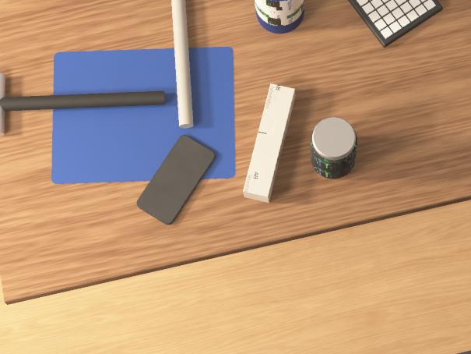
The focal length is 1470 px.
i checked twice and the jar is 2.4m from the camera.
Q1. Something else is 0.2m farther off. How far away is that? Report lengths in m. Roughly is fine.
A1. 2.6m

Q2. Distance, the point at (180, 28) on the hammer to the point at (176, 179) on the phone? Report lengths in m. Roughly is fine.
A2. 0.3m

